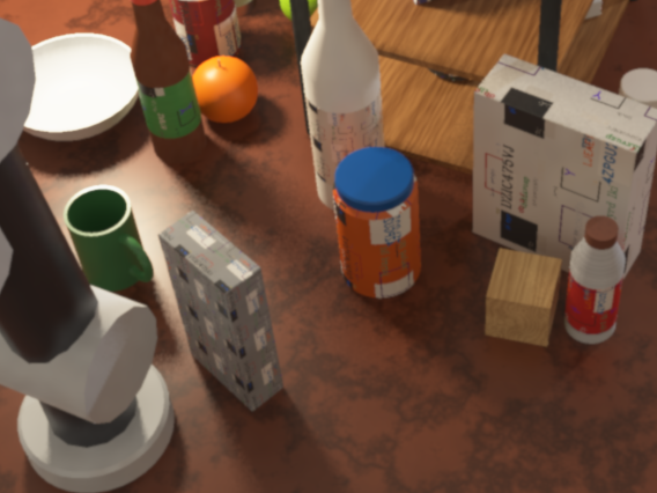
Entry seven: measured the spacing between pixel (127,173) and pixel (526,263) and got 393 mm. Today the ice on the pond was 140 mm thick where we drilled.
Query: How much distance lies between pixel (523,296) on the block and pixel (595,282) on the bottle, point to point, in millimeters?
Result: Roughly 61 mm
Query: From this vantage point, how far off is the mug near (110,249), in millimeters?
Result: Roughly 1066 mm
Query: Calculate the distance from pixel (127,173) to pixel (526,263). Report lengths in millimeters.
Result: 393 mm
